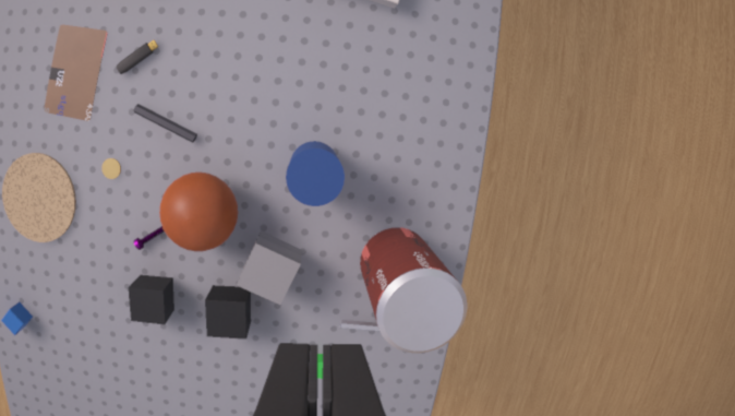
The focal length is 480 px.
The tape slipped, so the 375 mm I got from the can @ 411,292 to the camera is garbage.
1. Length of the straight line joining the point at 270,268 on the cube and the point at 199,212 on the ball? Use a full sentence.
From the point at 270,268 on the cube to the point at 199,212 on the ball it is 79 mm.
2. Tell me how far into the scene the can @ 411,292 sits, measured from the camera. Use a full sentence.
The camera is separated from the can @ 411,292 by 320 mm.
